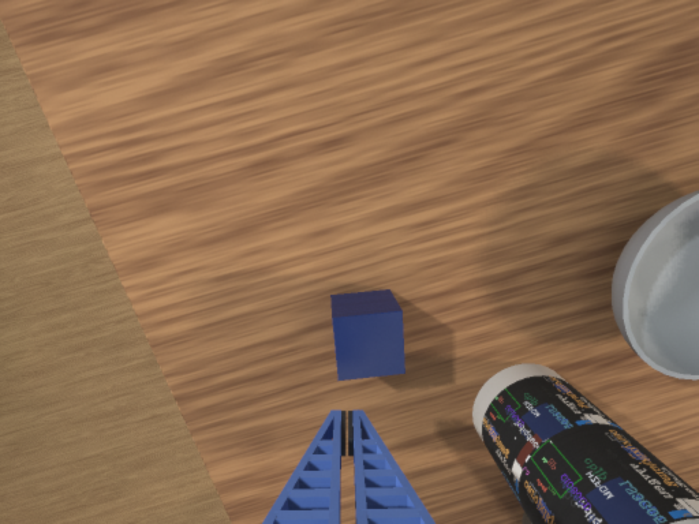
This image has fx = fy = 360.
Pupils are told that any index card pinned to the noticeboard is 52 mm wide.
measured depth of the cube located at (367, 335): 186 mm
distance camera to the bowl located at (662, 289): 229 mm
